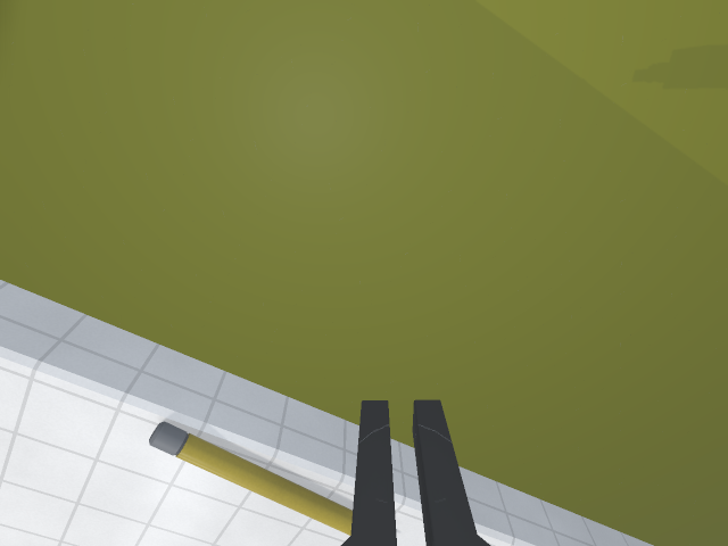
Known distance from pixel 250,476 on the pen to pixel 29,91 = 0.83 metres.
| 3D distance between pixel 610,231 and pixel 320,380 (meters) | 0.653 |
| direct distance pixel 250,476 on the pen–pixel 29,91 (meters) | 0.83 |
